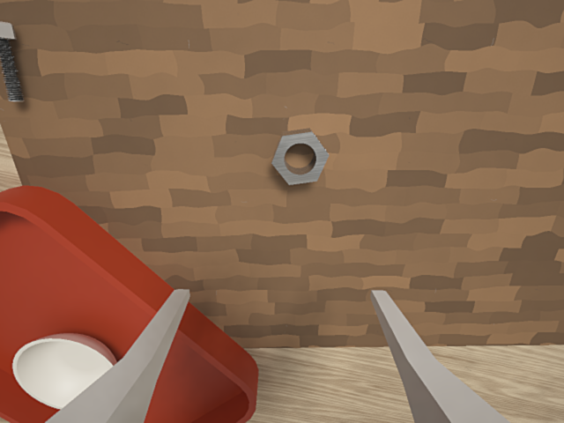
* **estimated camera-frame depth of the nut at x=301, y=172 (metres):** 0.206
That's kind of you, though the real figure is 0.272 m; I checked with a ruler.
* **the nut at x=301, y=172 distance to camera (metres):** 0.272
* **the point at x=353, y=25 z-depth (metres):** 0.241
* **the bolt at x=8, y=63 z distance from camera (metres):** 0.24
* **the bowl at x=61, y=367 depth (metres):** 0.369
